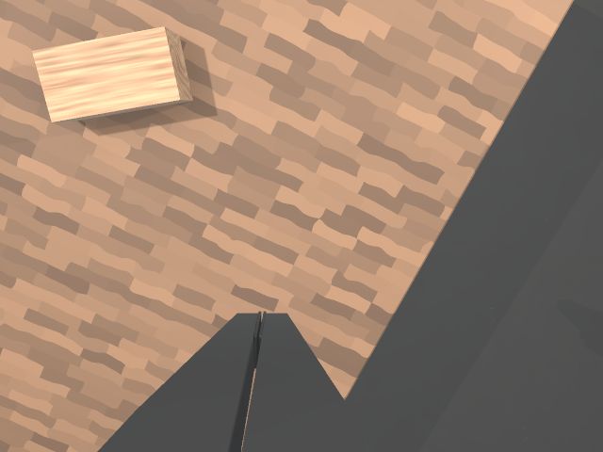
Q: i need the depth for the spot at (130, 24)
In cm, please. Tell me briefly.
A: Looks like 38.5 cm.
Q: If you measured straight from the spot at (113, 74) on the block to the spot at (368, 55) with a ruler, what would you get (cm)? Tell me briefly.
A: I get 19.2 cm.
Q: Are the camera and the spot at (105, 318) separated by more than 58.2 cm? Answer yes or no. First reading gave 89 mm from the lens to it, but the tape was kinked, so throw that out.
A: no
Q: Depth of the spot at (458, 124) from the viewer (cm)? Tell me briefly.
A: Roughly 39.9 cm.
